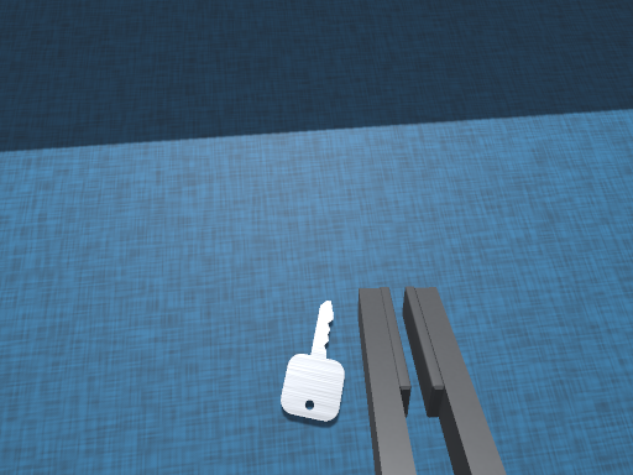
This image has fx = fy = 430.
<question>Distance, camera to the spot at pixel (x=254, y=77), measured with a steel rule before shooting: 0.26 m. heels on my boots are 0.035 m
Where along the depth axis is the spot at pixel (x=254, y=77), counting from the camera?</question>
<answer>0.26 m.</answer>
